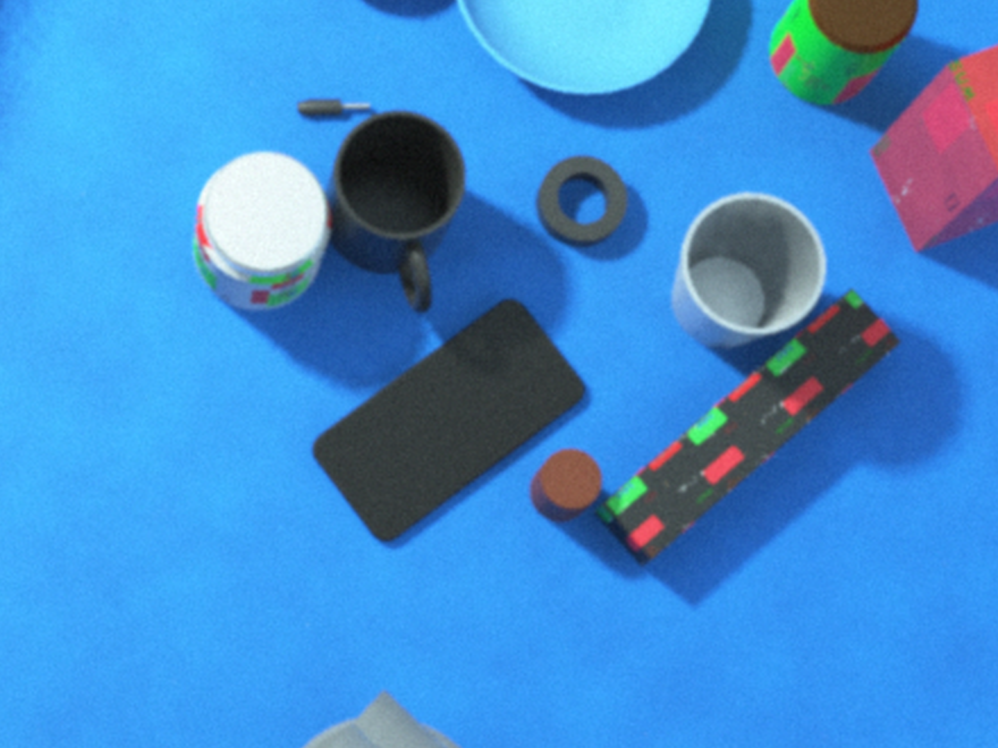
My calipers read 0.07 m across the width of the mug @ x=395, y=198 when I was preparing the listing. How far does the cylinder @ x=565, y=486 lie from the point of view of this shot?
1.82 m
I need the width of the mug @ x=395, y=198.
0.07 m
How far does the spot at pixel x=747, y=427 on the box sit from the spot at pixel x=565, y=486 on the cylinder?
0.11 m
